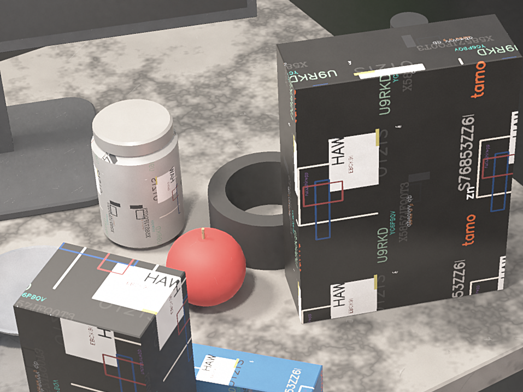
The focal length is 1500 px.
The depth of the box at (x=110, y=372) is 98.5 cm.
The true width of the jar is 7.1 cm.
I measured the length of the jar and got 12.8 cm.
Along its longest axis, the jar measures 12.8 cm.
